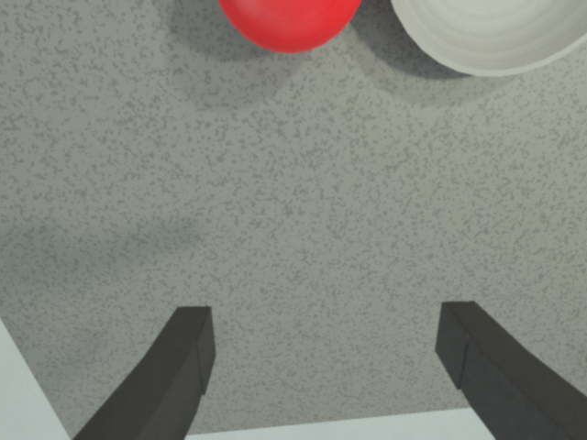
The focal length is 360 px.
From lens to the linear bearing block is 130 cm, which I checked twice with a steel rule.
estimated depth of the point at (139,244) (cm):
24.4
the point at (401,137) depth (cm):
22
